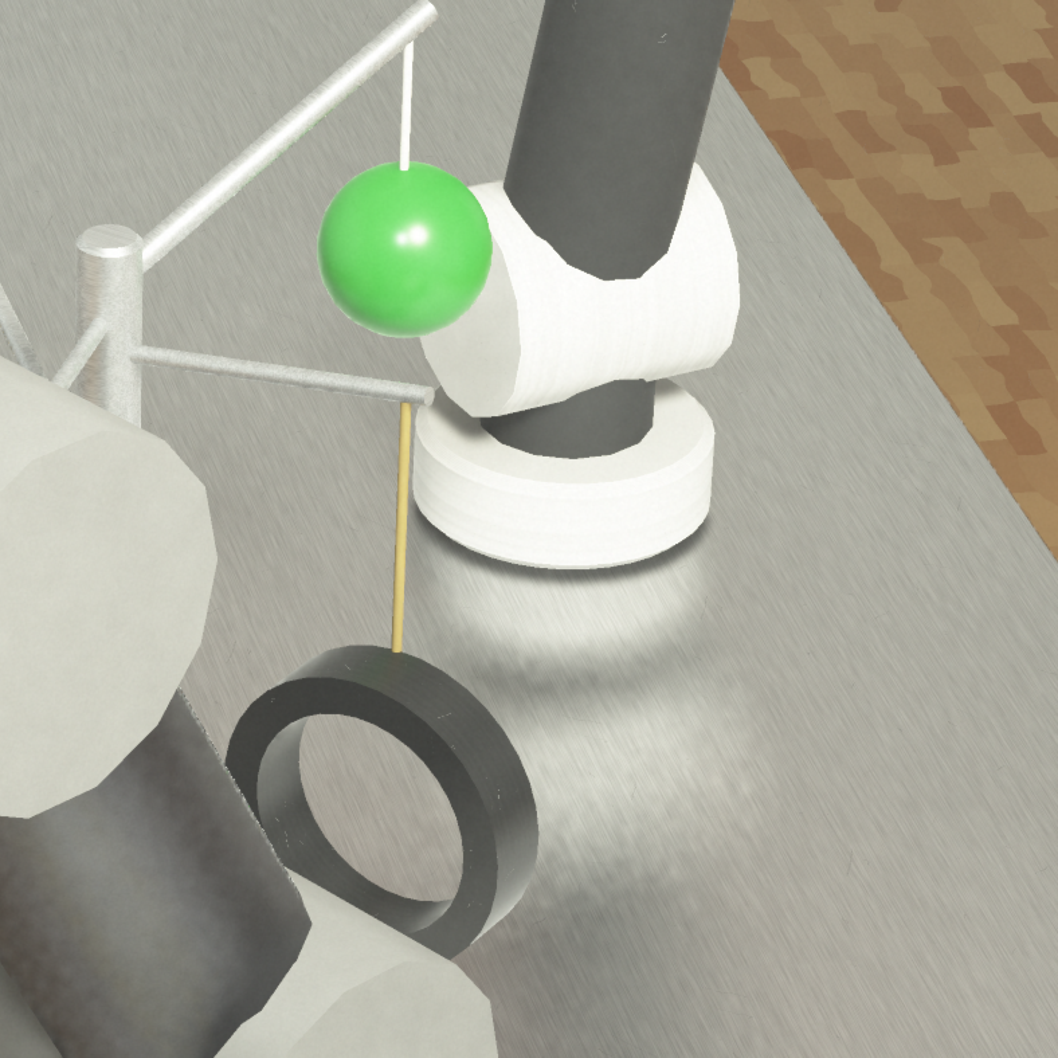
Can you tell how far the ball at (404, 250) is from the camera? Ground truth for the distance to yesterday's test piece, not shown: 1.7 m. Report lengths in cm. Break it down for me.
Actual span ≈ 5.6 cm
Opposite edges: (317, 249), (492, 249)
Span in the image = 492 − 317 = 175 px
Focal length ≈ 6020 px
Distance from the camera = focal length × actual span / span in the image = 6020 × 5.6 / 175 = 192.6 cm
